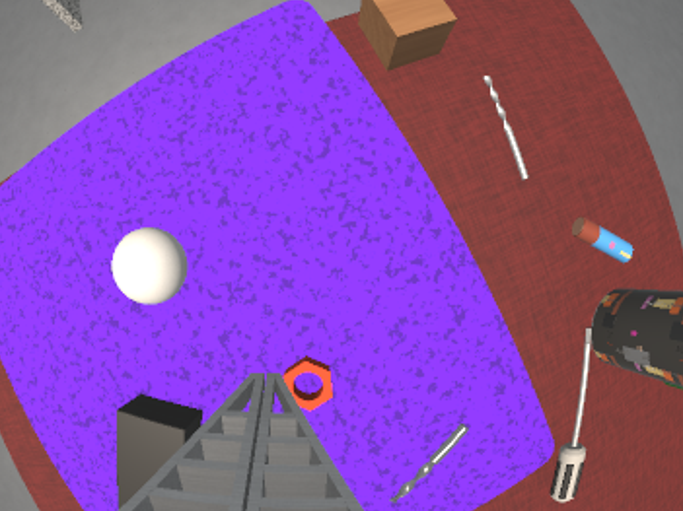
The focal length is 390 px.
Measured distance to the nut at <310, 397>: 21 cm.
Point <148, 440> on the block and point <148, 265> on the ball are 10 cm apart.
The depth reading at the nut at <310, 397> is 21 cm.
